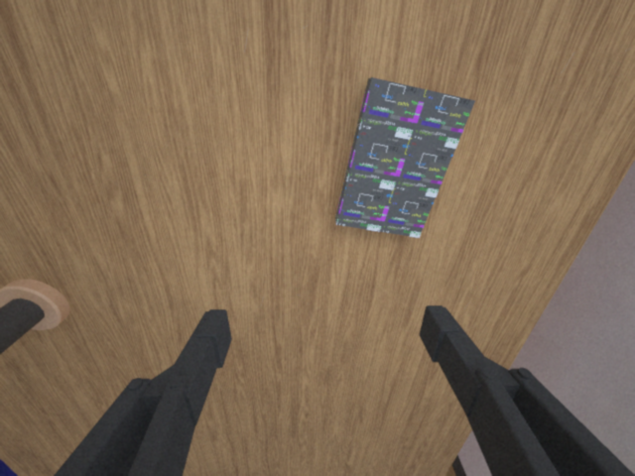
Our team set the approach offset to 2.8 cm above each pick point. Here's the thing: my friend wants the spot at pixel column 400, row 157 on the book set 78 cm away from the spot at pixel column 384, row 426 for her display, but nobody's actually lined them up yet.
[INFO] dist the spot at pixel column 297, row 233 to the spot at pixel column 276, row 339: 22 cm
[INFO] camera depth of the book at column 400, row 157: 31 cm
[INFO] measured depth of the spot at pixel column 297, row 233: 37.7 cm
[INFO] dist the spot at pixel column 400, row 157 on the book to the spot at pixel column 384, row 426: 63.1 cm
